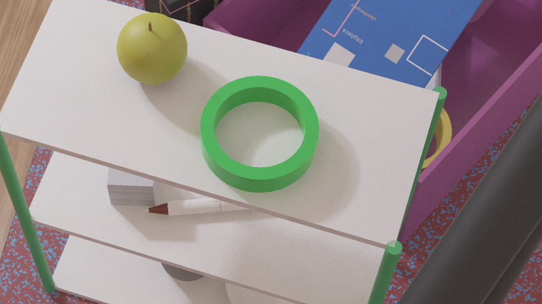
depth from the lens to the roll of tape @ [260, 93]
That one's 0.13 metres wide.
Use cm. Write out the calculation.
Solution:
Actual size = 13.0 cm, as given
Edges: (200, 134), (318, 134)
Size in pixels = 318 - 200 = 118 px
Focal length ≈ 1170 px
Distance = focal length * actual size / size in pixels = 1170 * 13.0 / 118 = 128.9 cm
